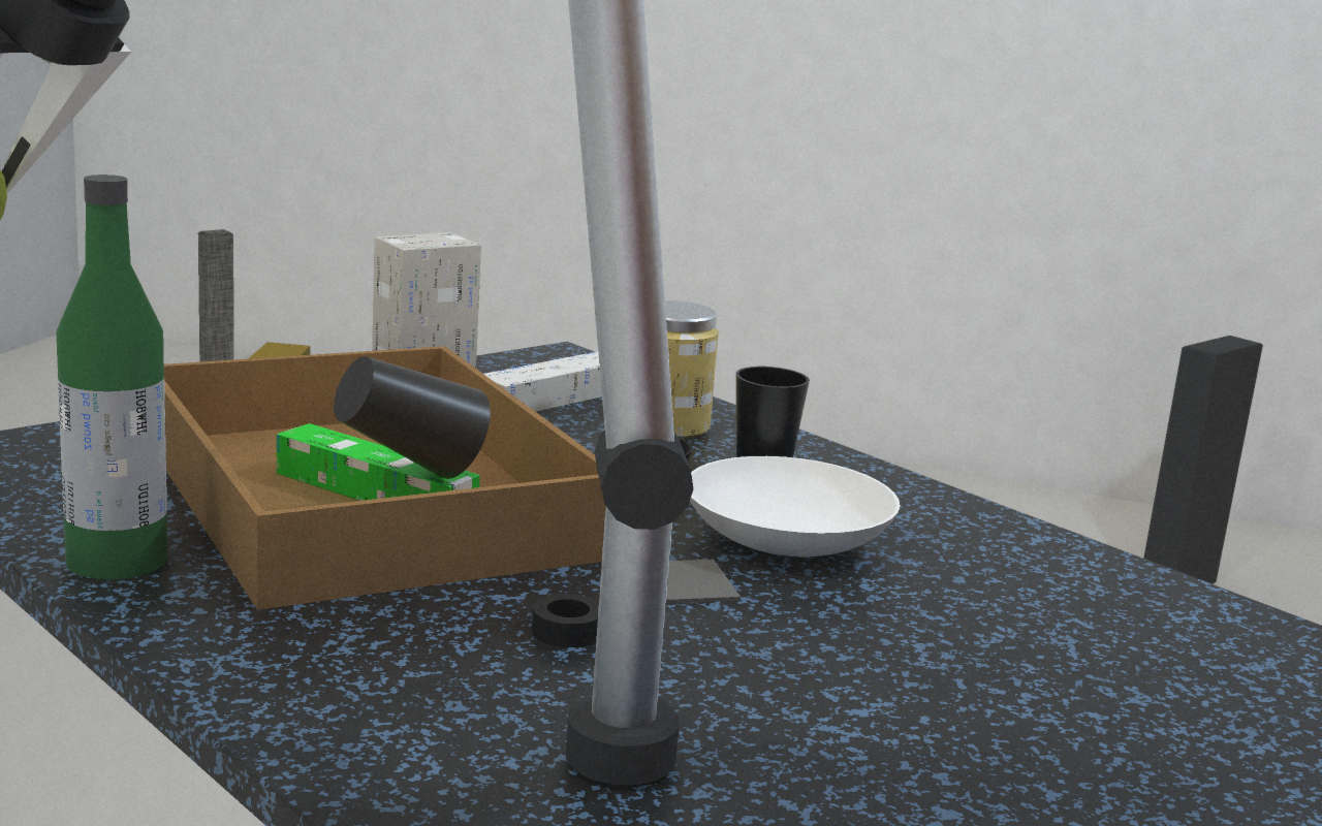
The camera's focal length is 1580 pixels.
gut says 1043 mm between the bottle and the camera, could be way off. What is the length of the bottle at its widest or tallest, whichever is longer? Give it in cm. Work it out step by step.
Depth ~ 116.9 cm
Edges: (103, 174), (119, 579)
Span in the image = sqrt((119 - 103)**2 + (579 - 174)**2) = 405 px
Physical span = depth * span in the image / focal length = 116.9 * 405 / 1580 = 30.0 cm
